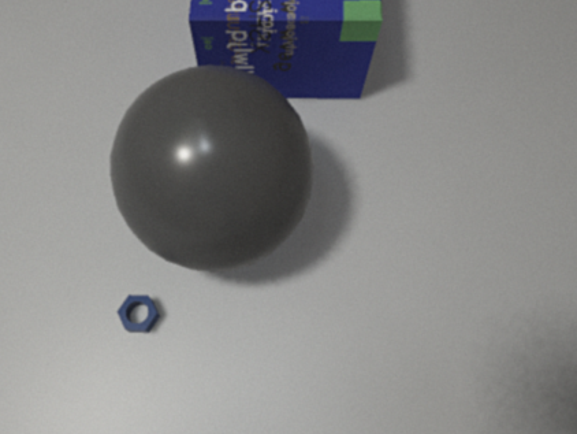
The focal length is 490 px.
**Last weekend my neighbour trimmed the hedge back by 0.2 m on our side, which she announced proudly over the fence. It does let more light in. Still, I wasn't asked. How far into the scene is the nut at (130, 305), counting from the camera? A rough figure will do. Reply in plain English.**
Its depth is about 0.17 m.

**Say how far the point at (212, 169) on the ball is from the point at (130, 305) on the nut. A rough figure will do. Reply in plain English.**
I'd say 0.07 m.

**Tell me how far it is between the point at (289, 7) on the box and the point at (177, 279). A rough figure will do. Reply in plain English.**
Around 0.11 m.

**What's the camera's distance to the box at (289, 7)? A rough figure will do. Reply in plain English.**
The box at (289, 7) sits about 0.18 m away.

